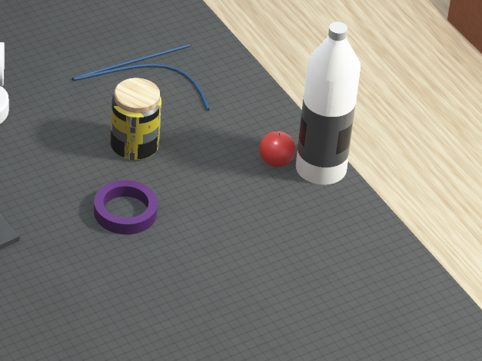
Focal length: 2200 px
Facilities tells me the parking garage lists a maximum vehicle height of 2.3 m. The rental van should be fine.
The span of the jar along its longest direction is 0.14 m.
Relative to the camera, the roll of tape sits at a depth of 3.64 m.
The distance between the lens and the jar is 3.72 m.
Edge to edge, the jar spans 0.08 m.
